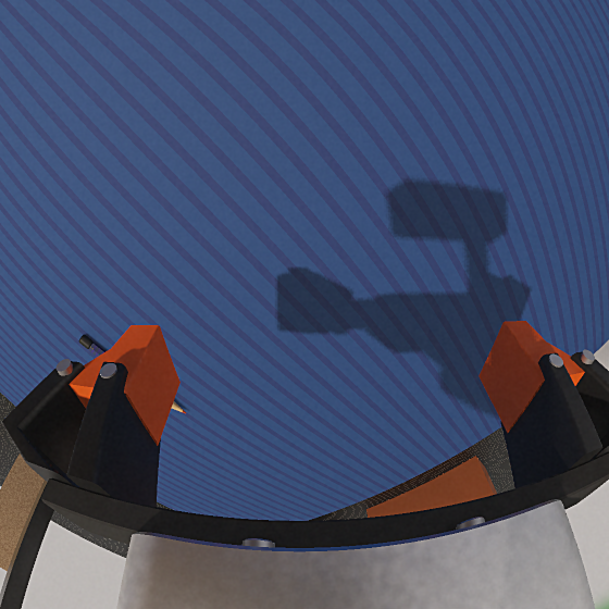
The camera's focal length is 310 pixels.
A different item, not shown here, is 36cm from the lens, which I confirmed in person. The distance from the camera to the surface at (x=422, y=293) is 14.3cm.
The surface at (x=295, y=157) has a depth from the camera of 11.2cm.
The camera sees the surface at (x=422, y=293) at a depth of 14.3cm.
